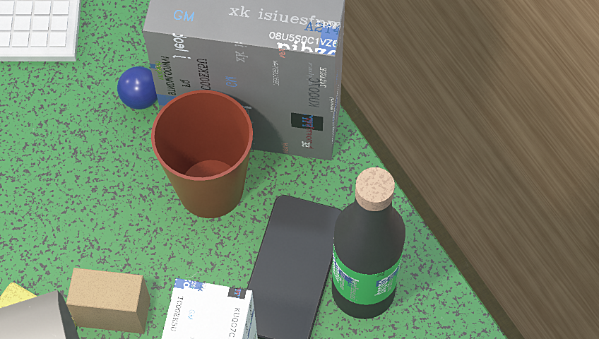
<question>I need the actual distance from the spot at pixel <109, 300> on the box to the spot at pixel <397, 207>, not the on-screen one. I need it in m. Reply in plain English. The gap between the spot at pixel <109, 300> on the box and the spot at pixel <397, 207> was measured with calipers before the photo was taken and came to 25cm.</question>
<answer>I get 0.25 meters.</answer>
